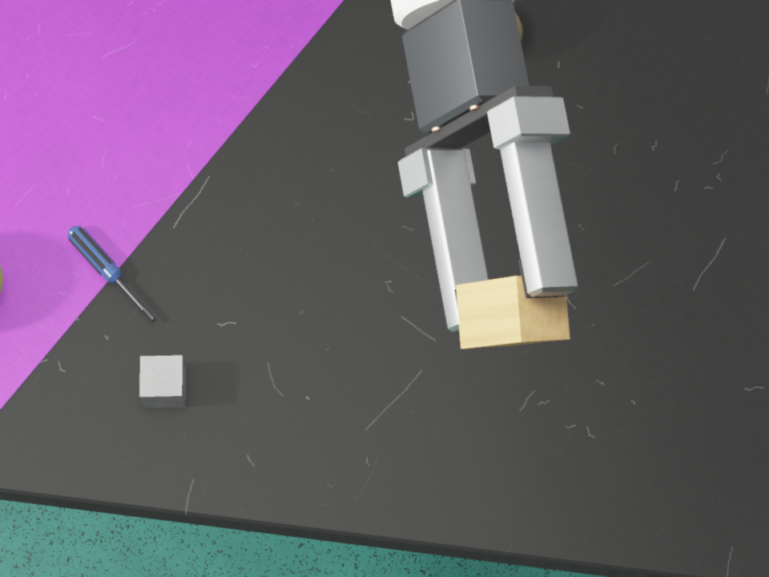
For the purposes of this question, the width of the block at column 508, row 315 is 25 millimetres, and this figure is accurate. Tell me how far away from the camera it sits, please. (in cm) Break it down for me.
True span = 2.5 cm, as given
Edge pixels: (510, 277), (515, 345)
Span in pixels = √((515 − 510)² + (345 − 277)²) = 68 px
Focal length ≈ 2320 px
Depth = focal length × true span / span in pixels = 2320 × 2.5 / 68 = 85.3 cm
